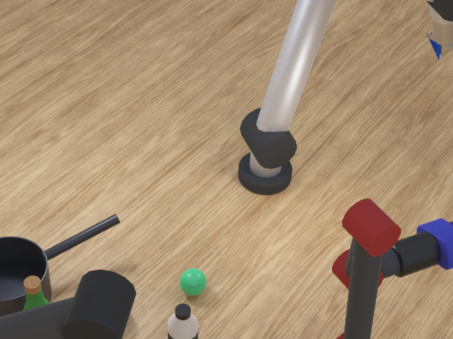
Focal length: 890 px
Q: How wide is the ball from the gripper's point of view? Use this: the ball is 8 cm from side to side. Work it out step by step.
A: Real size = 8.0 cm (given)
No estimate is needed, so the answer is 8.0 cm.
